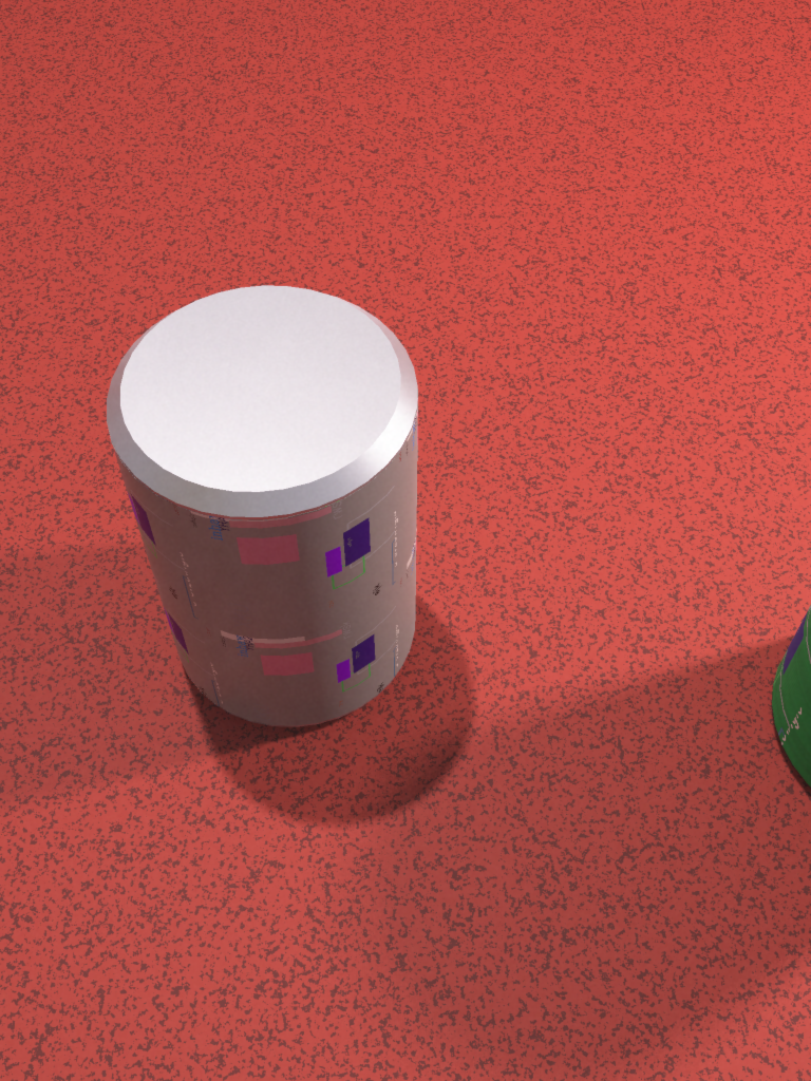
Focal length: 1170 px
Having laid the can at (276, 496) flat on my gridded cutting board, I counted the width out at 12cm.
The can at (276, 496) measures 12cm across.
